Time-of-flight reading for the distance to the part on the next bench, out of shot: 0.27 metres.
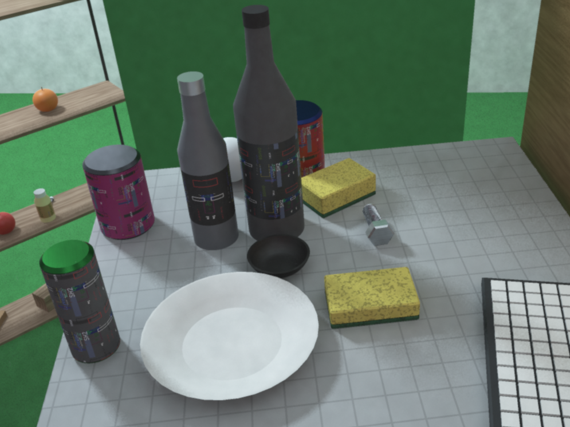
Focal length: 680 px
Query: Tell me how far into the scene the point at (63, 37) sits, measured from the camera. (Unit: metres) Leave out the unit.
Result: 3.276
